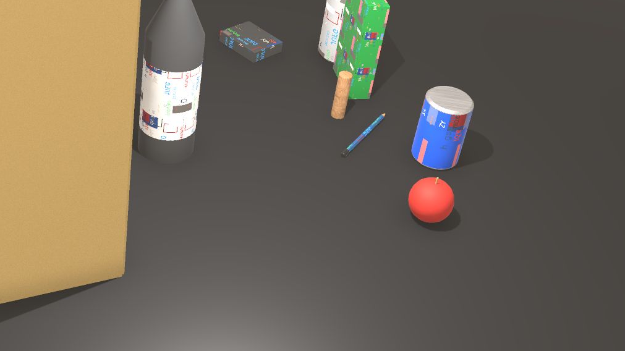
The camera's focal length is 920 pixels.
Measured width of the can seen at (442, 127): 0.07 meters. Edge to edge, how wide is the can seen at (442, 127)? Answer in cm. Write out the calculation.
Actual span = 7.0 cm, as given
There's nothing to calculate: the width is 7.0 cm.
